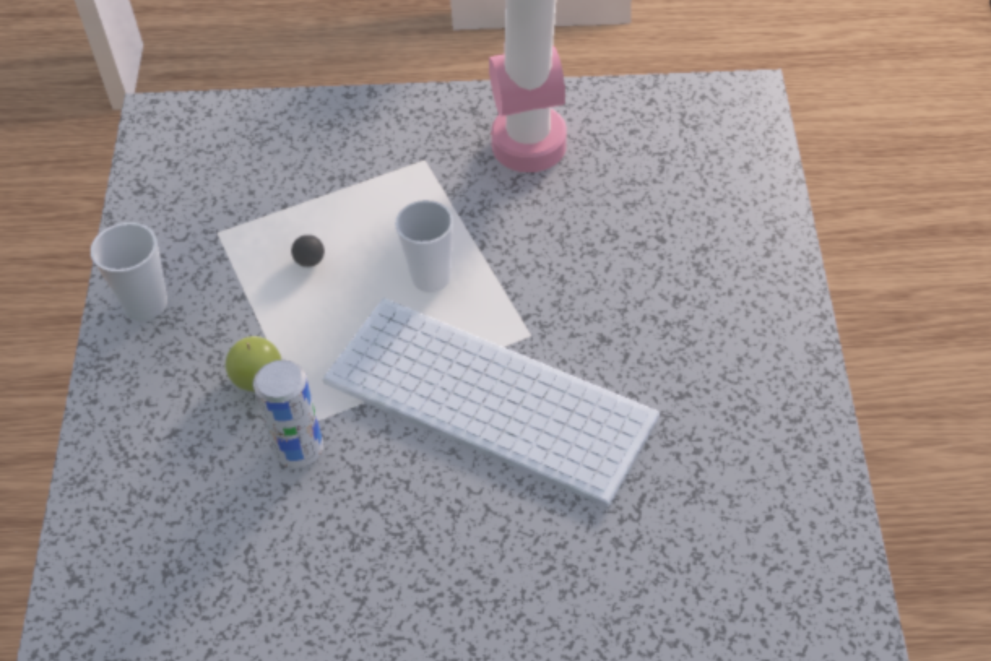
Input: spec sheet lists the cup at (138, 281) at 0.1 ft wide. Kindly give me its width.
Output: 0.1 ft.
